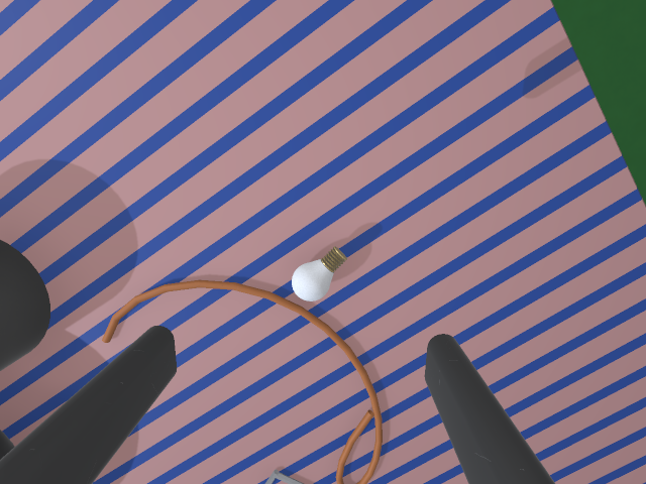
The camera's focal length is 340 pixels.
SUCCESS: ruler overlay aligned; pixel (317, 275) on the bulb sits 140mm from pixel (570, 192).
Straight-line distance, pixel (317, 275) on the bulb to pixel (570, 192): 140mm.
